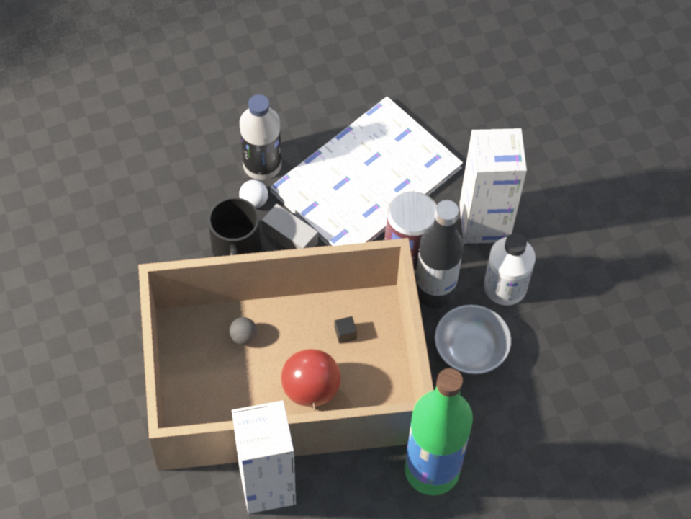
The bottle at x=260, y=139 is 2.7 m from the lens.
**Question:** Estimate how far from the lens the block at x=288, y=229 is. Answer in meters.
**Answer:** approximately 2.72 m

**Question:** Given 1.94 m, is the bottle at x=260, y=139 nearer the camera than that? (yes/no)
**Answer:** no

